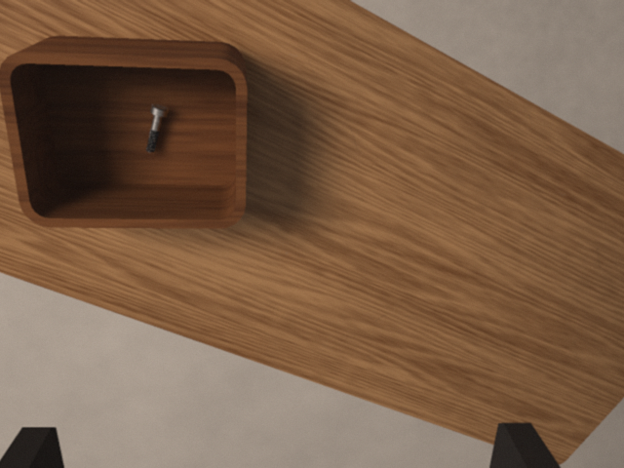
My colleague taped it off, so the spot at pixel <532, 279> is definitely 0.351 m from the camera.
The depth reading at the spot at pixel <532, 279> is 0.351 m.
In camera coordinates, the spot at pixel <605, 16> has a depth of 0.287 m.
